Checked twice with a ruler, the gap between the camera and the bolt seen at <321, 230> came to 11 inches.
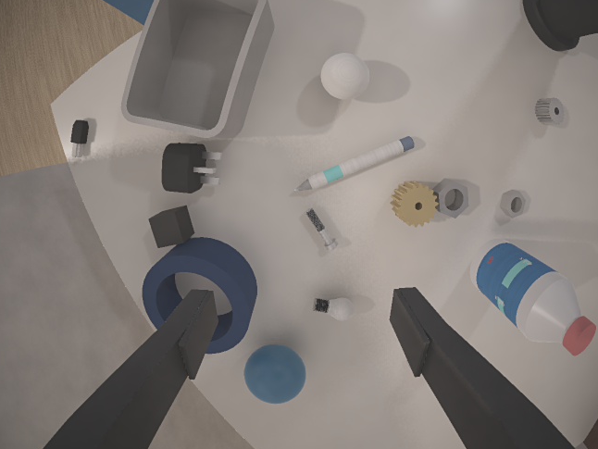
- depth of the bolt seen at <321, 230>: 11 inches.
